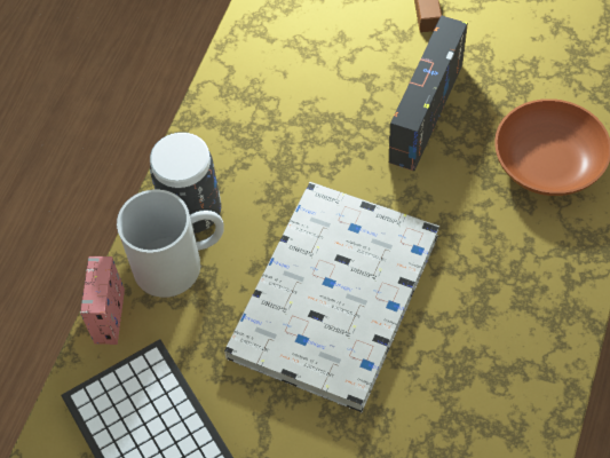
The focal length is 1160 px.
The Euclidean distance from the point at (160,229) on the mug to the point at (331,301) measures 0.23m.
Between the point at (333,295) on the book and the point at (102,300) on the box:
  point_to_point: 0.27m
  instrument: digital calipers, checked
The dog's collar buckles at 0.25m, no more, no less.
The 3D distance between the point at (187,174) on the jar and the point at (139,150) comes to 1.14m.
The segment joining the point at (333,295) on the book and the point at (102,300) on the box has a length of 0.27m.
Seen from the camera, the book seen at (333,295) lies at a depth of 1.37m.
